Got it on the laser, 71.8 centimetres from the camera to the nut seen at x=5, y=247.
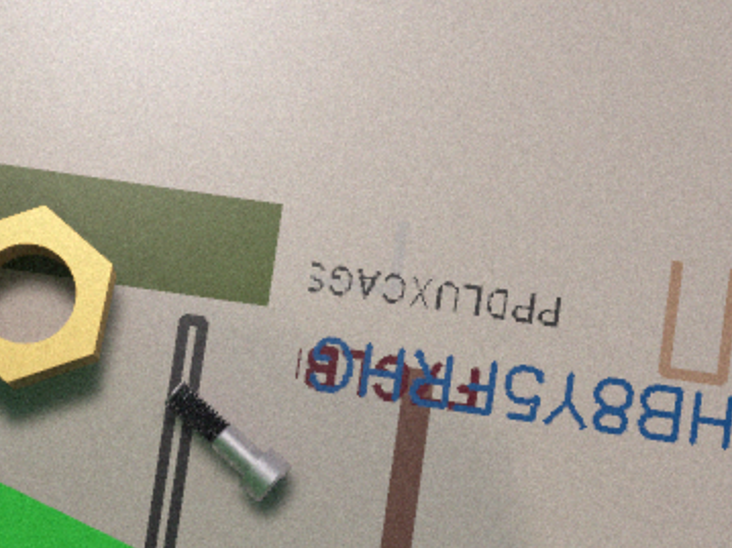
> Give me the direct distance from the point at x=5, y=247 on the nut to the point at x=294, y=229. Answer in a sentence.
It comes to 7.4 centimetres.
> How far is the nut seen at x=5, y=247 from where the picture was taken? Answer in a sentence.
The depth is 71.8 centimetres.
